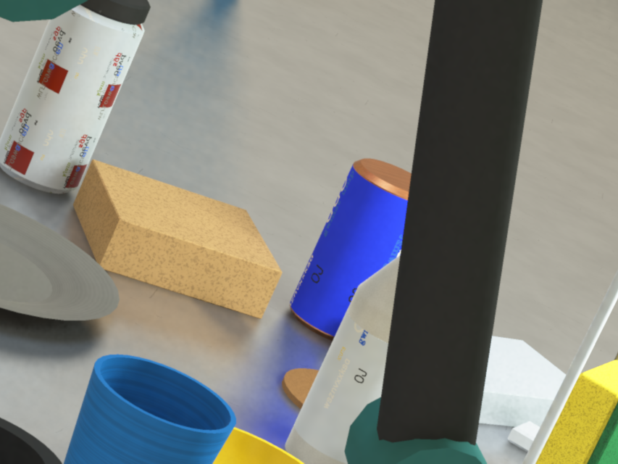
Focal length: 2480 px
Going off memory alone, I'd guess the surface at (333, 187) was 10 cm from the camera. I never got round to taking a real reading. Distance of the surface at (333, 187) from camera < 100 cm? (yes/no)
No.
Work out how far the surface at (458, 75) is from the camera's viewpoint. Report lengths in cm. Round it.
103
